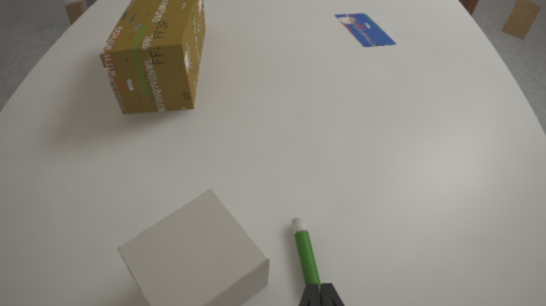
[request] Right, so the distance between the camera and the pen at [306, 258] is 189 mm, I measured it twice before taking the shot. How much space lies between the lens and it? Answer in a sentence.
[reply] It's 189 mm.
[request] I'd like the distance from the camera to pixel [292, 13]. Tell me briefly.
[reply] 395 mm.
